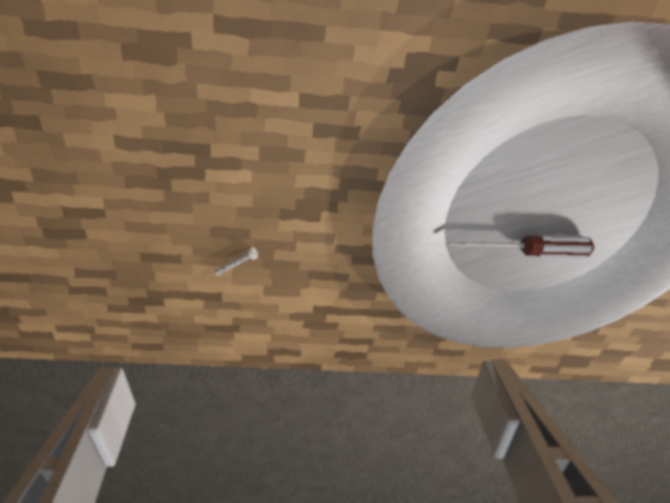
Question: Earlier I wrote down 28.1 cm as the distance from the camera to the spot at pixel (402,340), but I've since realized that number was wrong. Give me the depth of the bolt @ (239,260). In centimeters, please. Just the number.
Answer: 29.4

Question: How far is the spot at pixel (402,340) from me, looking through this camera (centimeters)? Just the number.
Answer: 36.1

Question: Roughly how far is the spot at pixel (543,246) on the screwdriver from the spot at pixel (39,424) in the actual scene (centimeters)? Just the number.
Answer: 173.8

